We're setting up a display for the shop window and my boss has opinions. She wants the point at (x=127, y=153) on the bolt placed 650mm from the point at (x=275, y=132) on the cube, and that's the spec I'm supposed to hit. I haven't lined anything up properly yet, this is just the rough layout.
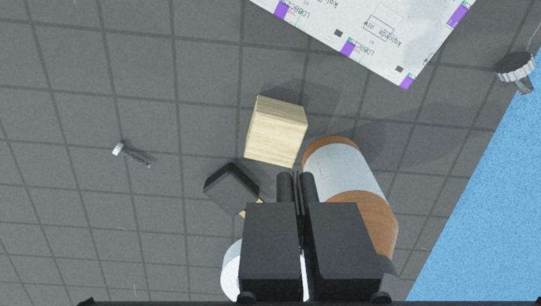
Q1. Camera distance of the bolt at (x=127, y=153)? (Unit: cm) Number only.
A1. 27.3

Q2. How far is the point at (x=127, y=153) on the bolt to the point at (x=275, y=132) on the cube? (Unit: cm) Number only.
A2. 14.5

